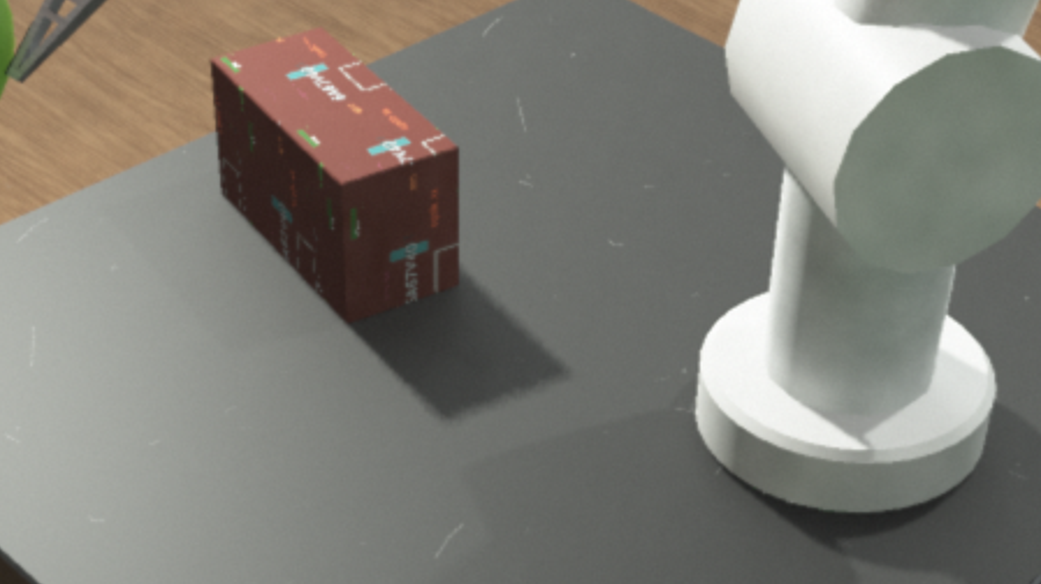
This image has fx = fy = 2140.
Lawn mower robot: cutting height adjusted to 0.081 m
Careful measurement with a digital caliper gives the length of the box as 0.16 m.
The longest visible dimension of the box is 0.16 m.
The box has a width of 0.099 m.
